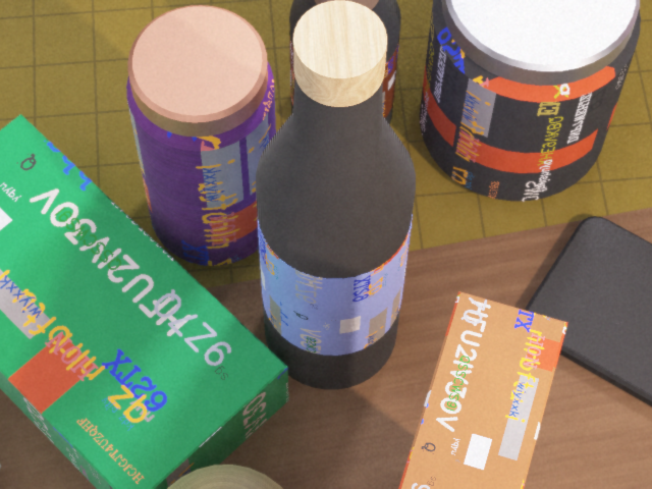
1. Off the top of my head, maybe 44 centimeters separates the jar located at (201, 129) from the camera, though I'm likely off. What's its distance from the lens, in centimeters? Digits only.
60.9
